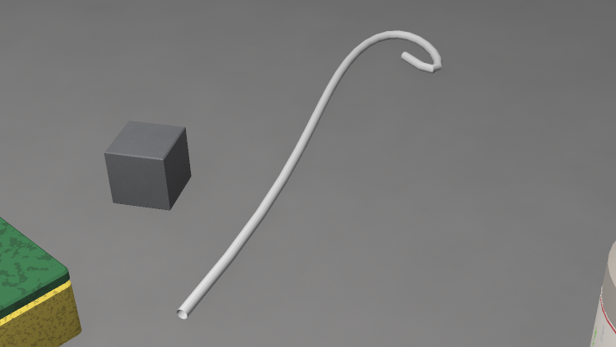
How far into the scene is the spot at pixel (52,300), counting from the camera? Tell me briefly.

Seen from the camera, the spot at pixel (52,300) lies at a depth of 40.7 cm.

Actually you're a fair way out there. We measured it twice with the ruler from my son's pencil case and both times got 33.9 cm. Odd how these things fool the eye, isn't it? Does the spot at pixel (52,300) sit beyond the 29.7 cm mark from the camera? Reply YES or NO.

YES

